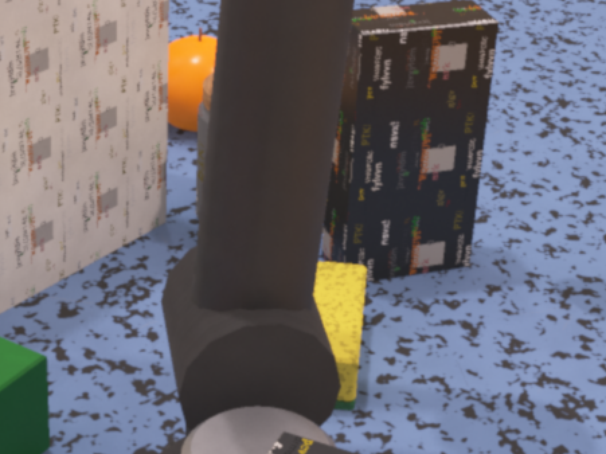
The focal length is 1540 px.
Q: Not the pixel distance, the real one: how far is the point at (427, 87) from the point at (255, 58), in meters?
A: 0.325 meters
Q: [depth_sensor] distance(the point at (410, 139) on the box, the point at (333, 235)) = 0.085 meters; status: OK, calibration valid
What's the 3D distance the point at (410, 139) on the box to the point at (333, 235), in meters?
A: 0.085 meters
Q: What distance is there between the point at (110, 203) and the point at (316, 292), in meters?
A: 0.159 meters
